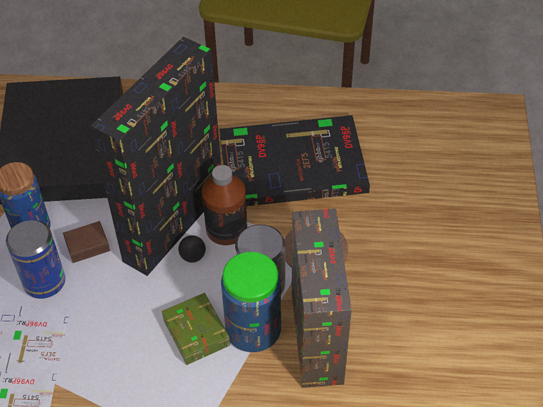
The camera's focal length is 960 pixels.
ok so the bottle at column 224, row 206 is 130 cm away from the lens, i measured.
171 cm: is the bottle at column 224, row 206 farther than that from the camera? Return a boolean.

False

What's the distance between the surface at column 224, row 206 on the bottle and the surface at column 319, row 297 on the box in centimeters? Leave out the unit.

26

